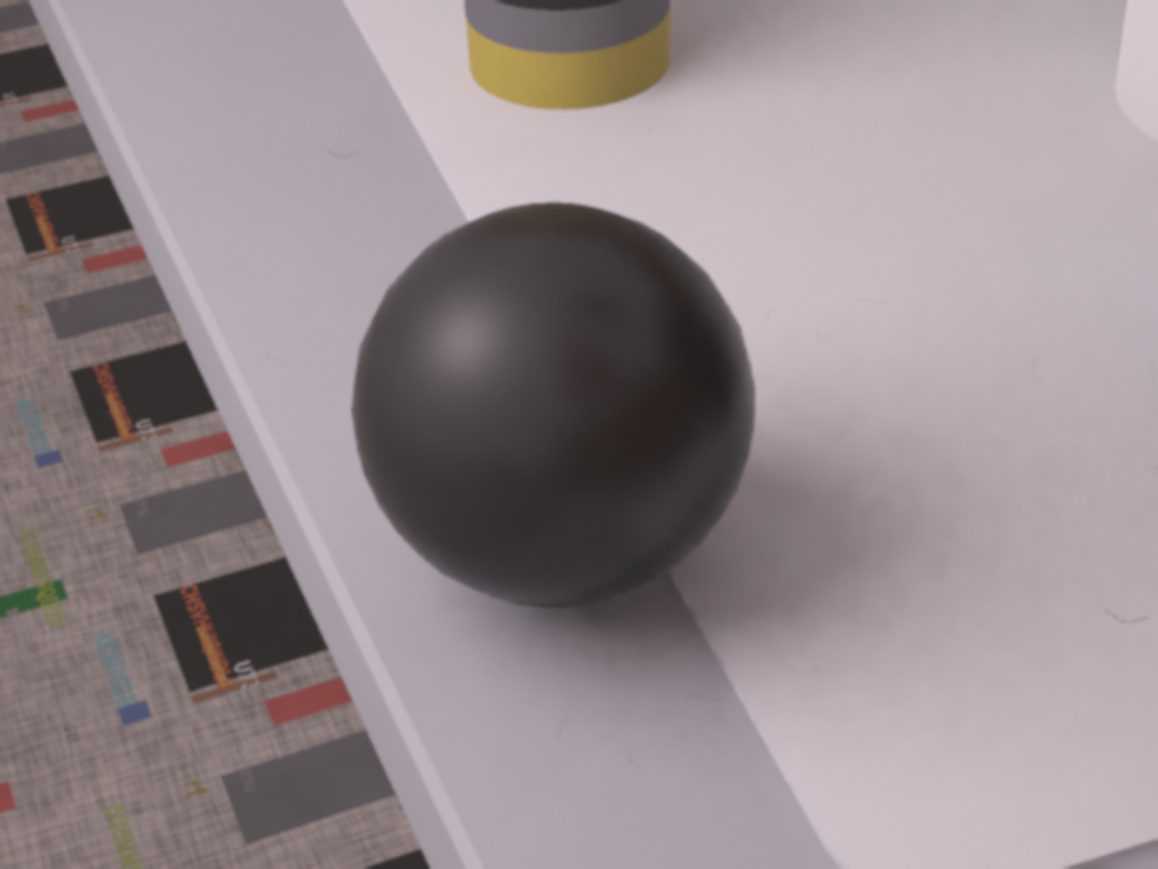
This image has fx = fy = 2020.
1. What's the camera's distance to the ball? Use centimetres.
30.3 cm.
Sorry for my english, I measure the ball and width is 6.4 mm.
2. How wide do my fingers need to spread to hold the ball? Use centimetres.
About 6.4 cm, going by the photo. Is 6.4 mm a typo?
